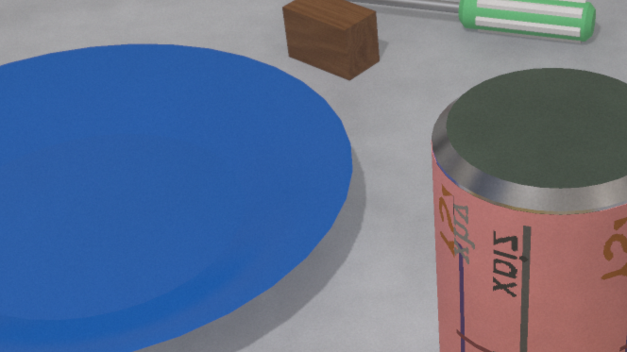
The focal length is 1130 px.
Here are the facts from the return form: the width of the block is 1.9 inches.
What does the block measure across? 1.9 inches
